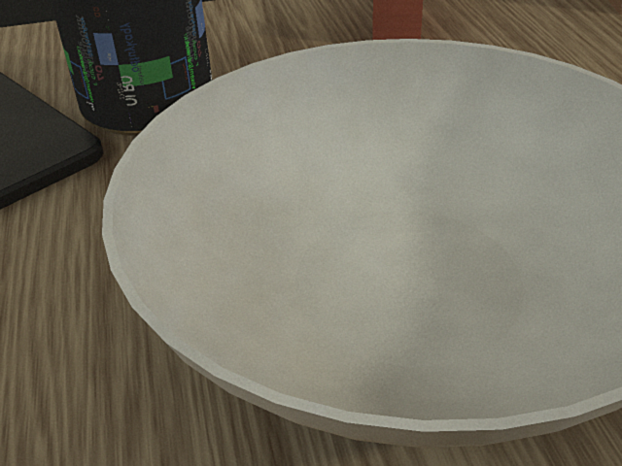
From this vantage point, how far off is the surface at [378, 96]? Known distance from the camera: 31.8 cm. 31.8 cm from the camera.
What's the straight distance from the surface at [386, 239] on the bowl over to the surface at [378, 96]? 6.7 cm
